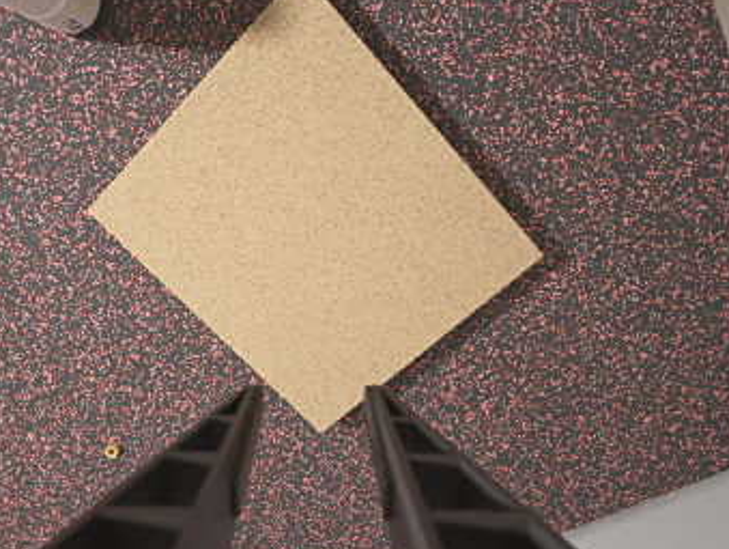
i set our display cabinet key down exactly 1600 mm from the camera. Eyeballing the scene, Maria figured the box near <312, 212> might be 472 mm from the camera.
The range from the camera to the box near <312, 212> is 290 mm.
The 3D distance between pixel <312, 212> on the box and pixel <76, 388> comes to 243 mm.
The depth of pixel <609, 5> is 299 mm.
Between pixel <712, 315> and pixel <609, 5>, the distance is 225 mm.
